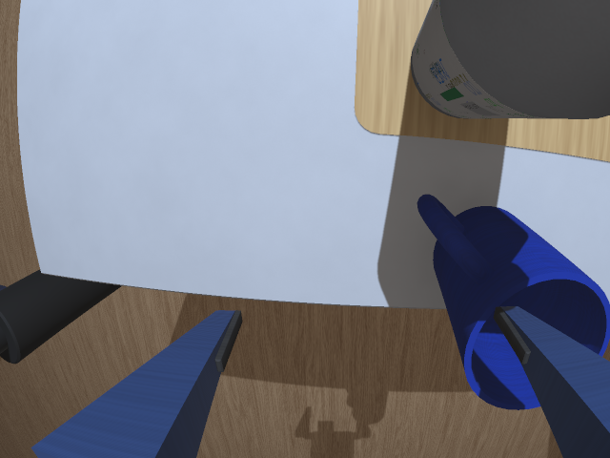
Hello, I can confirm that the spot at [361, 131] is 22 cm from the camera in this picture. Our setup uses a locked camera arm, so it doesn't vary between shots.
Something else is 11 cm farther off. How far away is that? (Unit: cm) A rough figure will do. 33 cm
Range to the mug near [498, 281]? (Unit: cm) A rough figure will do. around 13 cm
